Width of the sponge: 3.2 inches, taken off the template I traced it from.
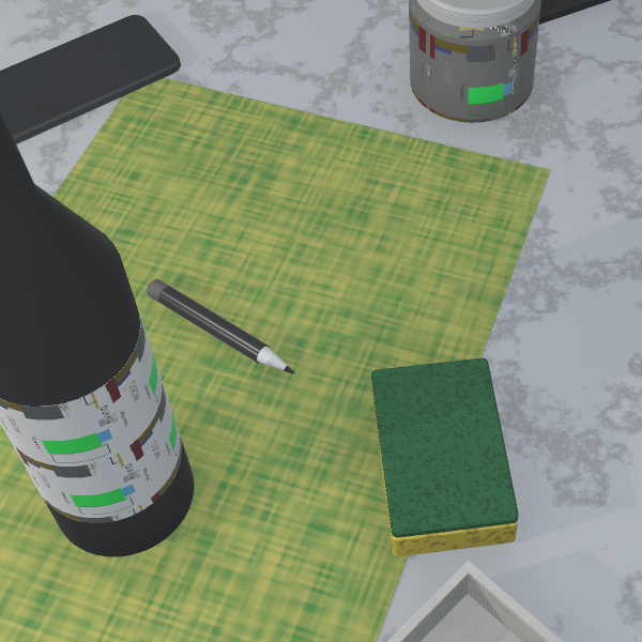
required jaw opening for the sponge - 3.2 inches
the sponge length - 5.1 inches
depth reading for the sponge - 30.3 inches
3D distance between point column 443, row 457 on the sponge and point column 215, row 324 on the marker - 8.1 inches
